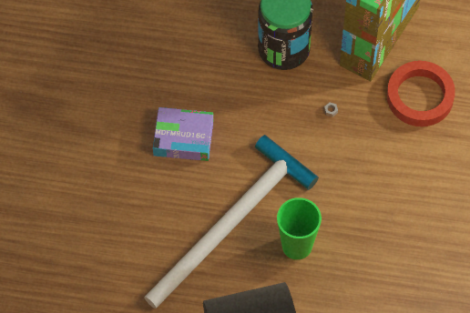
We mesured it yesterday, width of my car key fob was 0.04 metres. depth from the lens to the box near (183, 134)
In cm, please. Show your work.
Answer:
Actual span ≈ 8.8 cm
Edges: (155, 131), (210, 136)
Apparent span = √((210 − 155)² + (136 − 131)²) = 55 px
Focal length ≈ 1710 px
Depth = focal length × actual span ÷ apparent span = 1710 × 8.8 ÷ 55 = 273.6 cm
